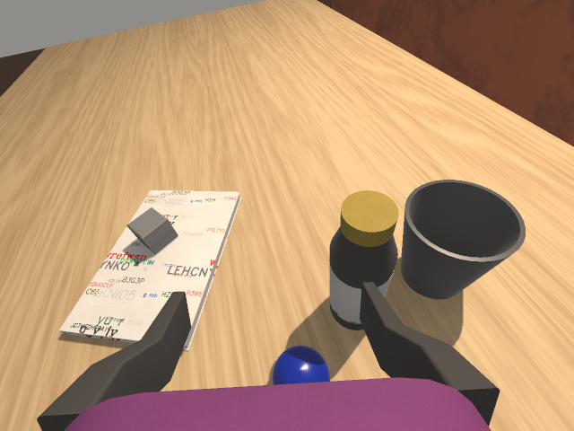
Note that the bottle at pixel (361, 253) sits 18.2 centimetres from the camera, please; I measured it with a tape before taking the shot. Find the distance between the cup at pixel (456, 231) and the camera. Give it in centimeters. 28.1 centimetres.
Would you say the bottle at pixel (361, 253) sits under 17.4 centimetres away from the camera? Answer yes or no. No.
